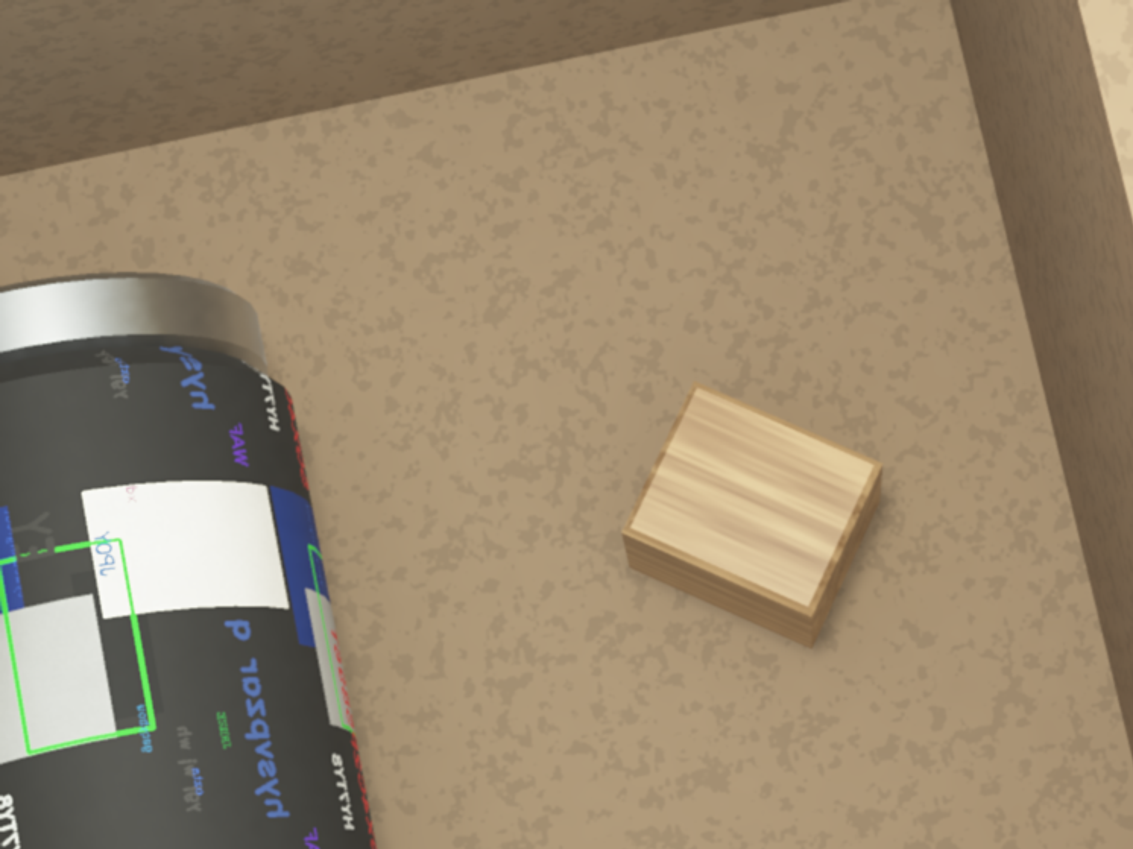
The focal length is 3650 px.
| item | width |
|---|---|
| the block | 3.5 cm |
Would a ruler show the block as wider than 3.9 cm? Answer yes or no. No
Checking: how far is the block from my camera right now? ~56.8 cm
